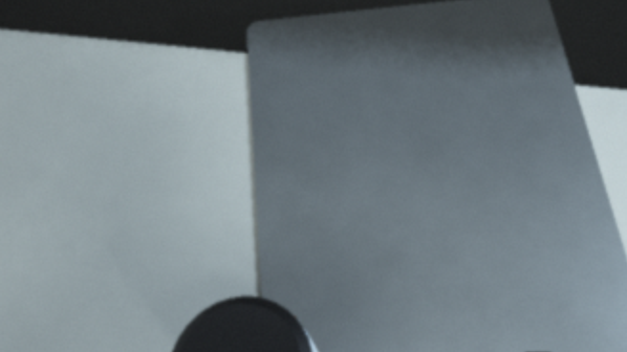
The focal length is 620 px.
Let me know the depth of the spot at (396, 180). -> about 39.2 centimetres
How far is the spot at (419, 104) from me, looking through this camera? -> about 41.2 centimetres
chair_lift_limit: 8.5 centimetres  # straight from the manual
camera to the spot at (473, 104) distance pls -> about 40.8 centimetres
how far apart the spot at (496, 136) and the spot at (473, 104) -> about 2.8 centimetres
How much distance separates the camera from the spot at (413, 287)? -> about 36.4 centimetres
